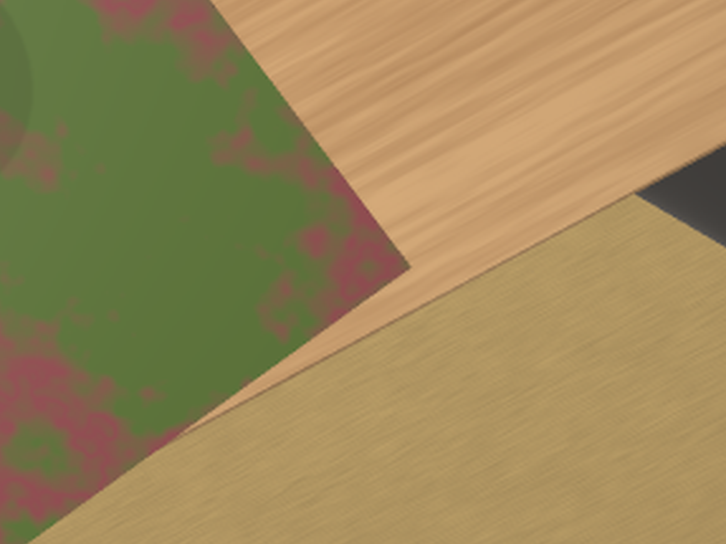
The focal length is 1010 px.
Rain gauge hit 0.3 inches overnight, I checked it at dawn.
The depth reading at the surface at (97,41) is 15.3 inches.
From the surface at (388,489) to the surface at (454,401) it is 6.1 inches.
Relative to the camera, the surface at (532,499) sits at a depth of 55.2 inches.
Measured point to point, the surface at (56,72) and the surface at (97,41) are 0.8 inches apart.
